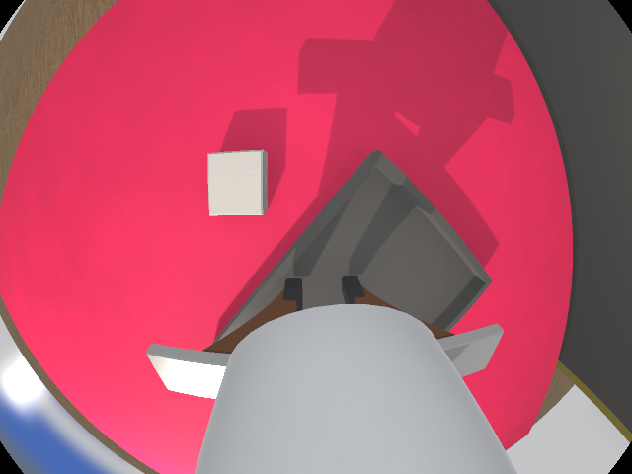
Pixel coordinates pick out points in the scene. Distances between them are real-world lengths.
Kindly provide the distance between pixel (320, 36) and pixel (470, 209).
147 millimeters

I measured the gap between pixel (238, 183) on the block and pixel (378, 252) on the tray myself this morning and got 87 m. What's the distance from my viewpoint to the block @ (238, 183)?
109 millimeters

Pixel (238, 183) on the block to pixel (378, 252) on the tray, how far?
That 87 m doesn't fit this picture. I'd estimate 87 millimeters.

